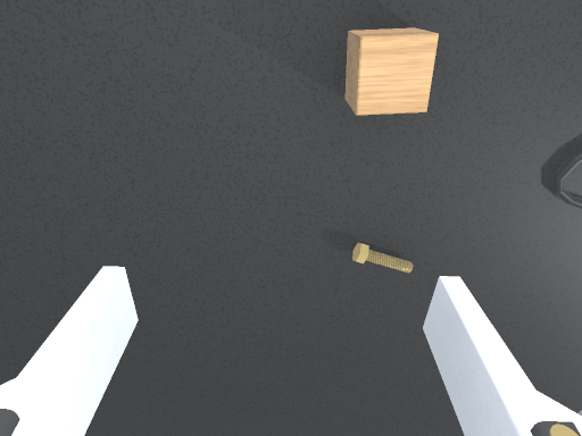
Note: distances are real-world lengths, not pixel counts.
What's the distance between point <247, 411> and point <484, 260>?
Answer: ~9.7 inches
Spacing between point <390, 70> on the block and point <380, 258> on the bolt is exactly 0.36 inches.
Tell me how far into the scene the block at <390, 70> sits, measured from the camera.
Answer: ~6.4 inches
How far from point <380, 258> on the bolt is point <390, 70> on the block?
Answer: 0.36 inches can't be right. It looks like about 4.9 inches.
